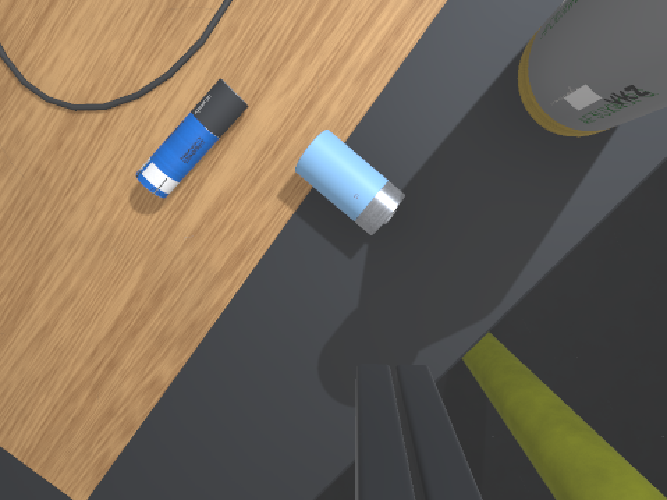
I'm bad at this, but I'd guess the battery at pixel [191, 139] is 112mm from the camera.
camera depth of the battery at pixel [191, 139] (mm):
222
